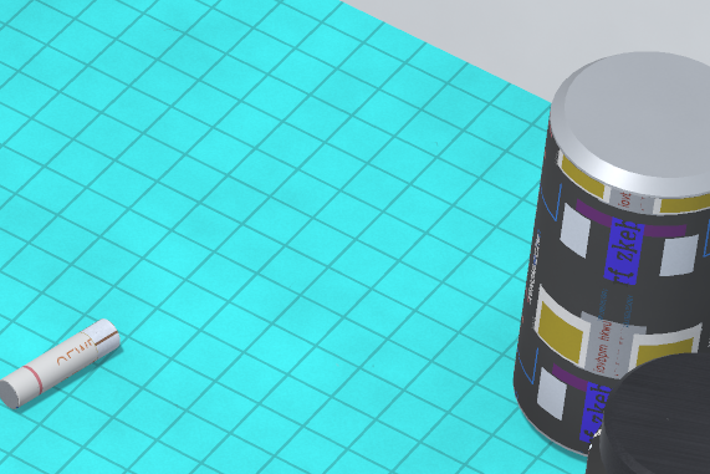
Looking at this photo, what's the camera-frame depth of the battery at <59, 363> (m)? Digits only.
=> 2.18
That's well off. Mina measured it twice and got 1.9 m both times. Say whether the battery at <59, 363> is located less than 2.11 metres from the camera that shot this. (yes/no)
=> yes
